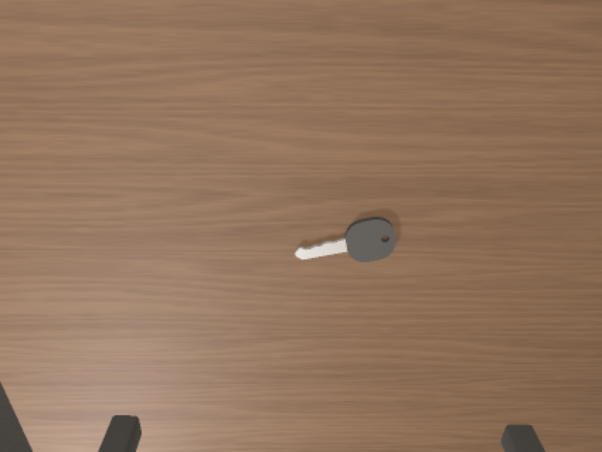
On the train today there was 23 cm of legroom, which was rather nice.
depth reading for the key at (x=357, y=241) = 22.8 cm
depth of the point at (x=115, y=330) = 25.7 cm
